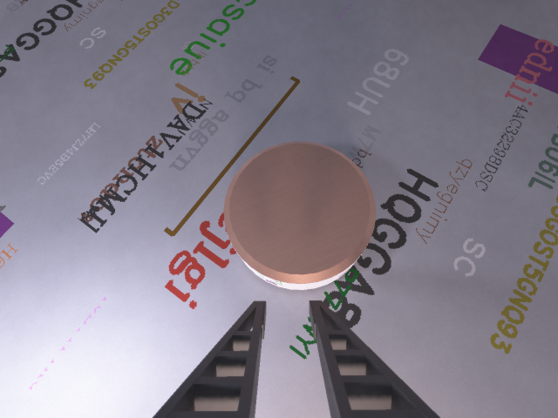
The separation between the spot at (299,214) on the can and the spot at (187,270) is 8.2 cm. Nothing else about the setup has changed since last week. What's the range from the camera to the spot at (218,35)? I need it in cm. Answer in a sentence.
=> Measured from the camera, the spot at (218,35) is 27.6 cm away.
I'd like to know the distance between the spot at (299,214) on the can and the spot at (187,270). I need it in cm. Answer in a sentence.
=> The distance from the spot at (299,214) on the can to the spot at (187,270) is 8.2 cm.
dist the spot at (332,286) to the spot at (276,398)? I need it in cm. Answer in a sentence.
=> The straight-line distance between the spot at (332,286) and the spot at (276,398) is 6.9 cm.
